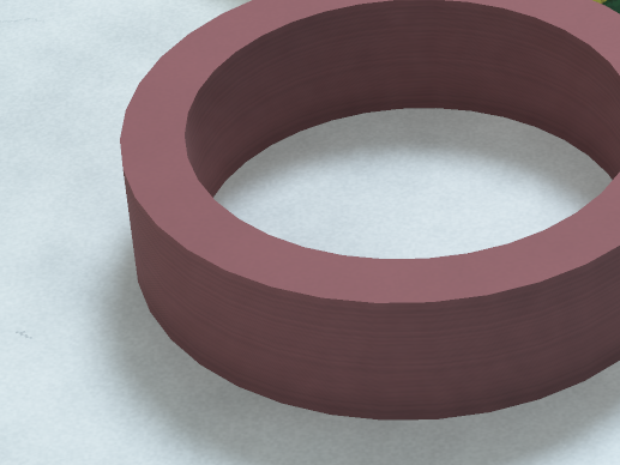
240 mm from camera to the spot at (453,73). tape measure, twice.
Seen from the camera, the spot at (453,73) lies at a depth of 240 mm.
